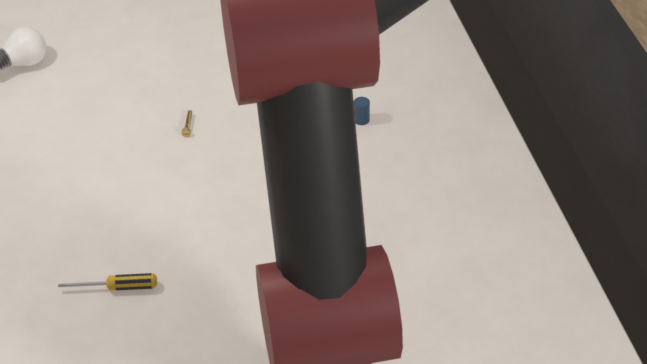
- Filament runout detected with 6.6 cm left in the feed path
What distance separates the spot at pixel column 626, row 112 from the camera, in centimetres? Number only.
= 133.9
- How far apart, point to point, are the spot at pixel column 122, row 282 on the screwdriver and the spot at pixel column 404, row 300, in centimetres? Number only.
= 30.2
